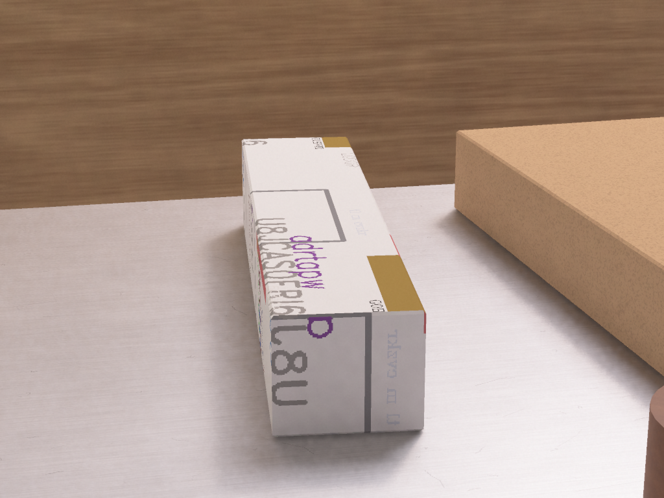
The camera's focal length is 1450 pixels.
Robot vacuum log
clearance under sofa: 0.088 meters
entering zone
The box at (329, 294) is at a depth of 0.407 meters.
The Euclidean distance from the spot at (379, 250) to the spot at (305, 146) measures 0.132 meters.
